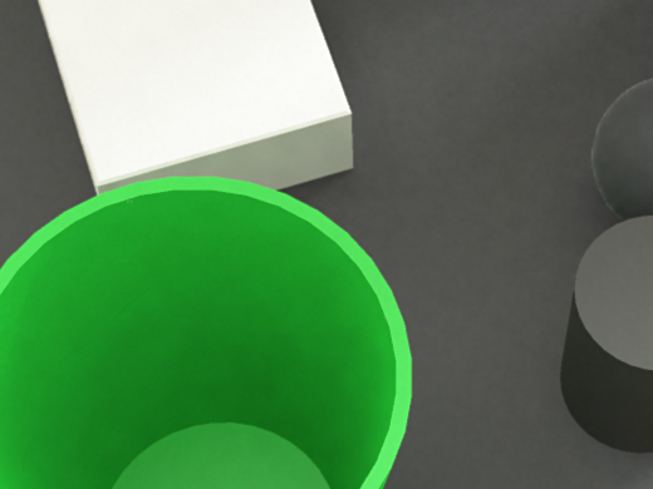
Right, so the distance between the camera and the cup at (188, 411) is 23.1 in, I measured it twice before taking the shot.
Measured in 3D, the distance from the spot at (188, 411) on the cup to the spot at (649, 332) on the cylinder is 4.7 in.
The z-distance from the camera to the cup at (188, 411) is 23.1 in.
